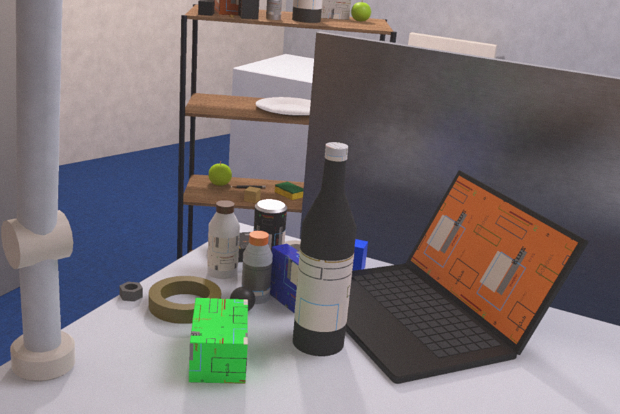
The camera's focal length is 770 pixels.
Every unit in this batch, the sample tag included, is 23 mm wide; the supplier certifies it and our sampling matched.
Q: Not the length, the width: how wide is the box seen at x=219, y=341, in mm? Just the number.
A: 74
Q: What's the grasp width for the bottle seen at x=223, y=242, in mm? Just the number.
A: 51
